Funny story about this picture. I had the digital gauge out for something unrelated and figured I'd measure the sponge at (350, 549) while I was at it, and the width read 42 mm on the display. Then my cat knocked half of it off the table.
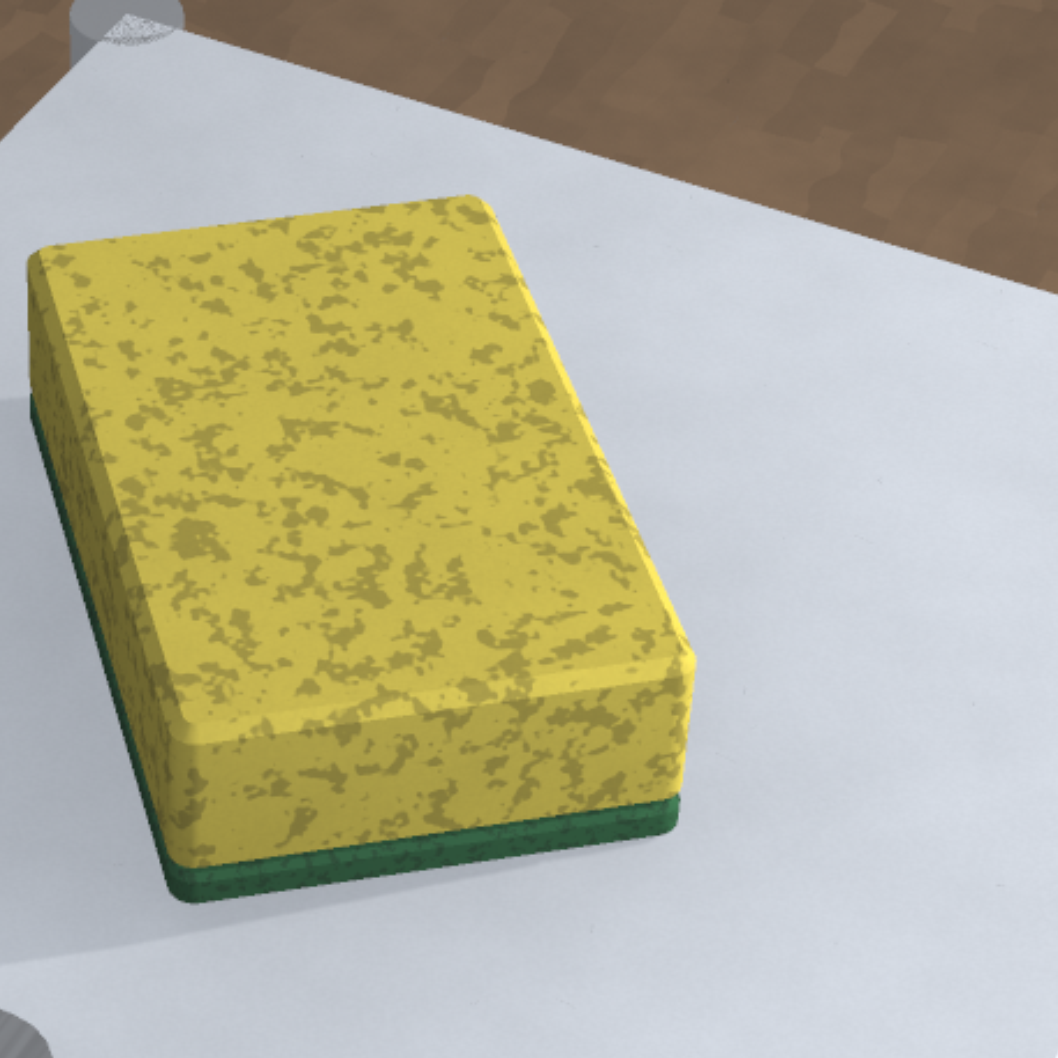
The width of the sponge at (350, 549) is 42 mm.
